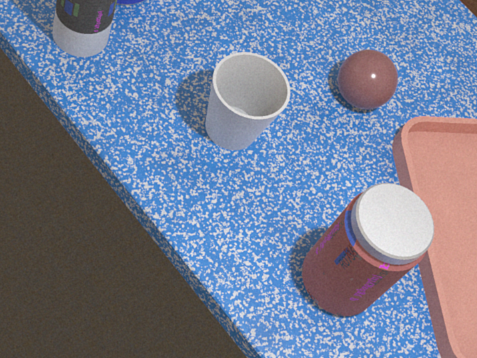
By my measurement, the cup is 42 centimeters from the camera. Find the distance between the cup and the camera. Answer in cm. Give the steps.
Depth ≈ 42.0 cm (given)
There's nothing to calculate: the depth is 42.0 cm.
